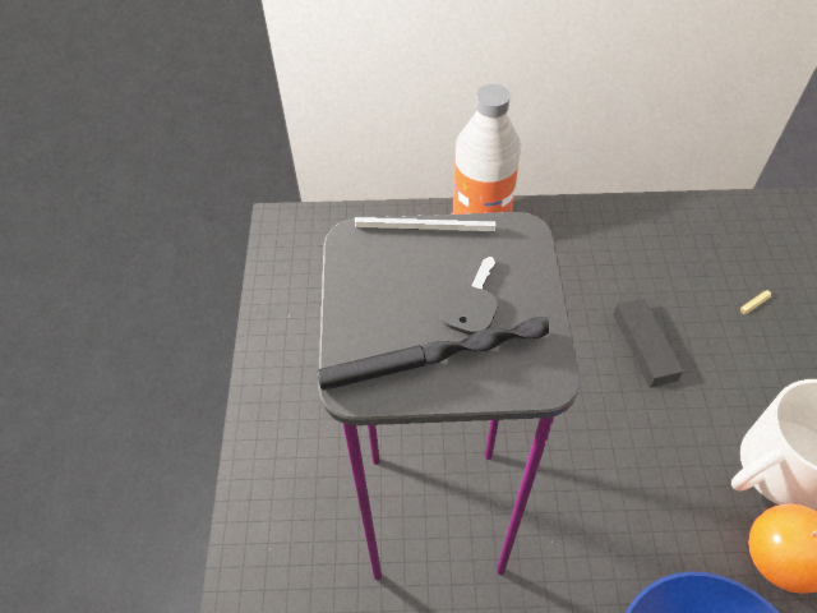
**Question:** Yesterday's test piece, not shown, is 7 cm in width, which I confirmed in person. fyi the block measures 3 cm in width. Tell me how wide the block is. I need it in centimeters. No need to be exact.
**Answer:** It's 3 cm, as stated.

